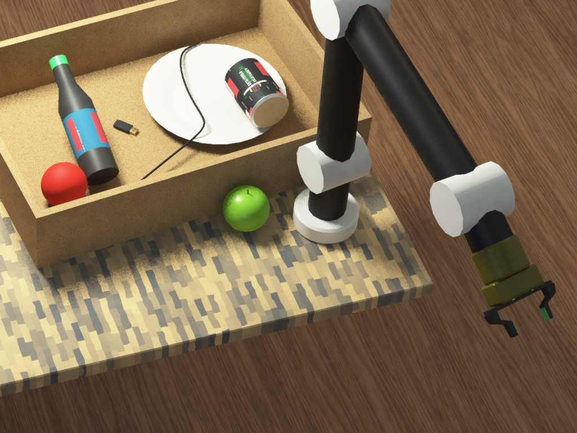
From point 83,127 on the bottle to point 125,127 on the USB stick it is 0.13 m.
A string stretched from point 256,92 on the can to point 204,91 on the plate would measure 0.15 m.
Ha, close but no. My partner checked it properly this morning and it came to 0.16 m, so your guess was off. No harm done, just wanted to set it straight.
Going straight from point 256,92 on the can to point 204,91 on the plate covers 0.16 m.
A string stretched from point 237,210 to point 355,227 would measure 0.22 m.
